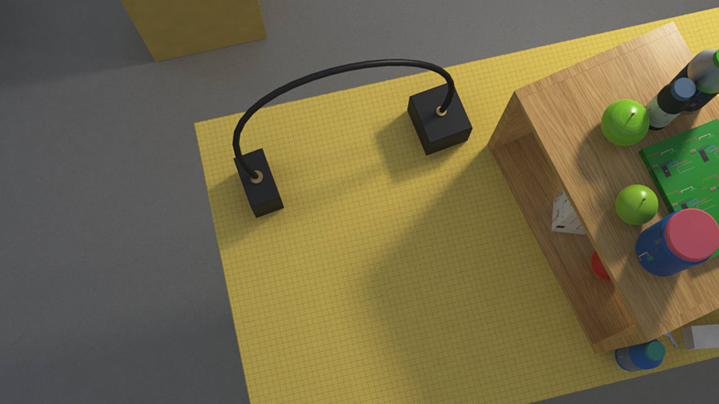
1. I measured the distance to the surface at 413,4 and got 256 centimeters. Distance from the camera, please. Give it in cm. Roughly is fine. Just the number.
256
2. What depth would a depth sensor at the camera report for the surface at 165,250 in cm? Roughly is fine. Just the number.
237
